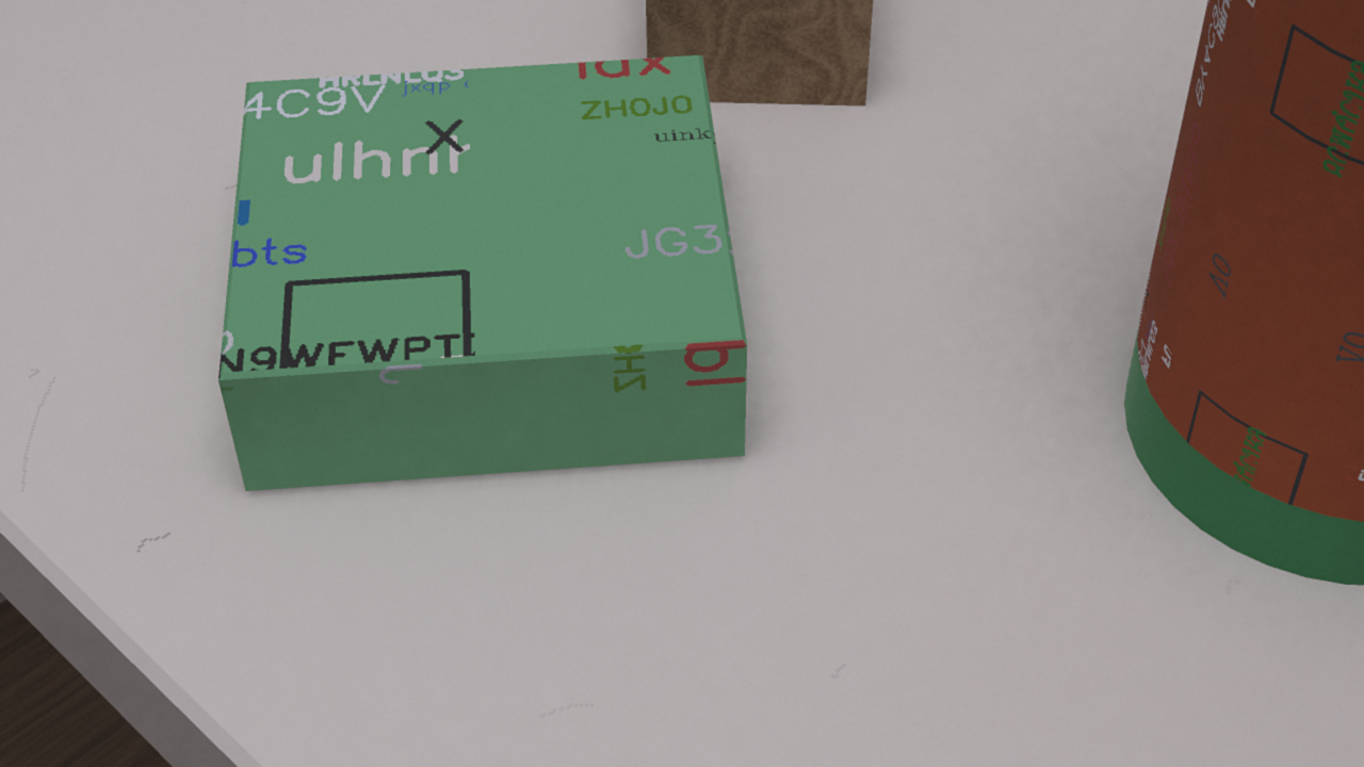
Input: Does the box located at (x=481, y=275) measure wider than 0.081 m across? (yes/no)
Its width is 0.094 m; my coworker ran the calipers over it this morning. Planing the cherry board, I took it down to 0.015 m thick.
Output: Yes
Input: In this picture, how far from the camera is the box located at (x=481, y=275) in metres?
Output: 0.383
